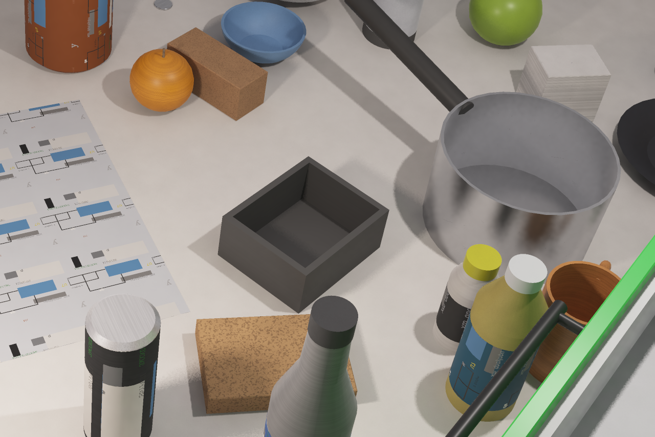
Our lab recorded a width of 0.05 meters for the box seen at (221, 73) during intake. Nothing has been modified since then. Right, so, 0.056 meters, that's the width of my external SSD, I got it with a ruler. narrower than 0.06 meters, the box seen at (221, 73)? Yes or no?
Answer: yes
